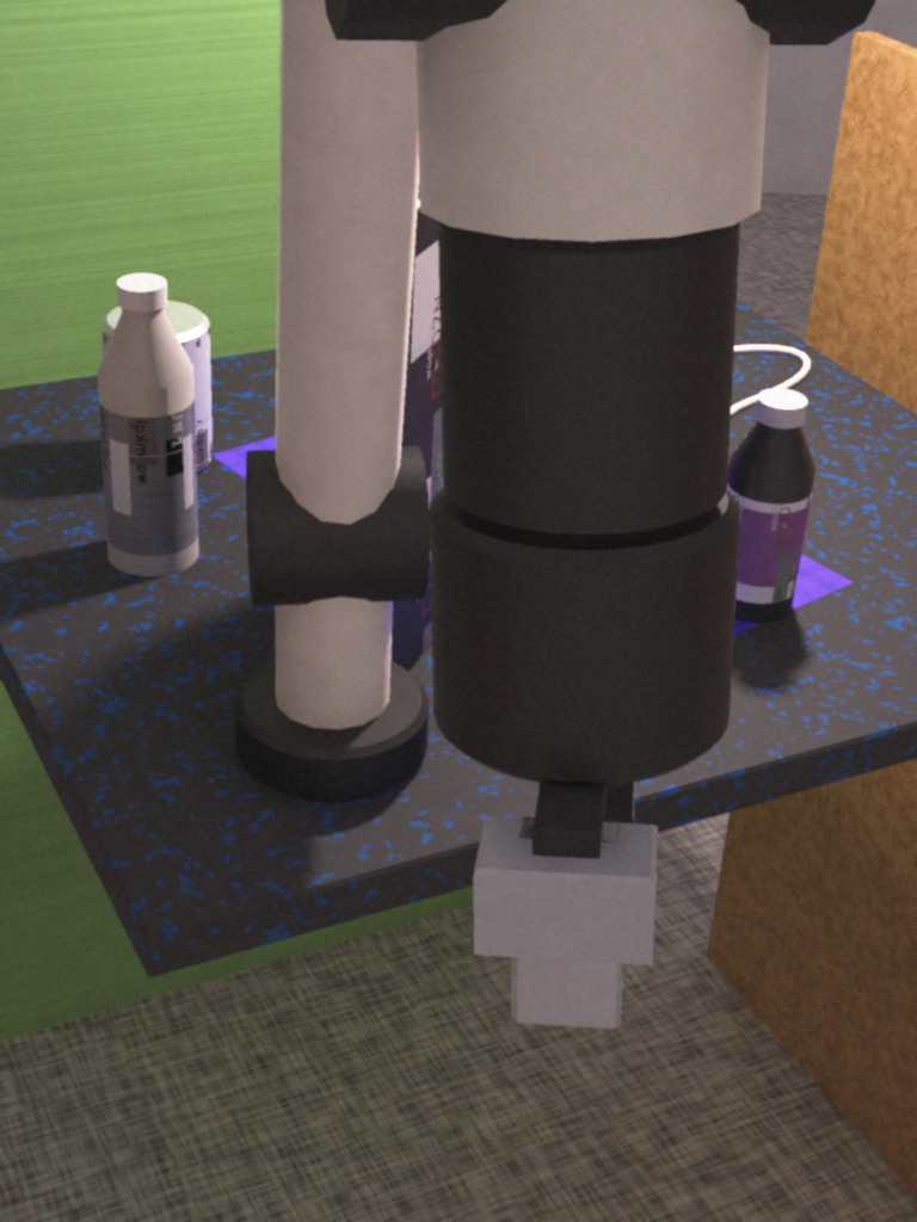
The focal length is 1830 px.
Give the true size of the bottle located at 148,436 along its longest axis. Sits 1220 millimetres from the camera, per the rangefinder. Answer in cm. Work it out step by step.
Distance ≈ 122.0 cm (as stated)
Endpoints: (142, 273), (152, 575)
Size in pixels = √((152 - 142)² + (575 - 273)²) = 302 px
Physical size = distance · size in pixels / focal length = 122.0 · 302 / 1830 = 20.1 cm
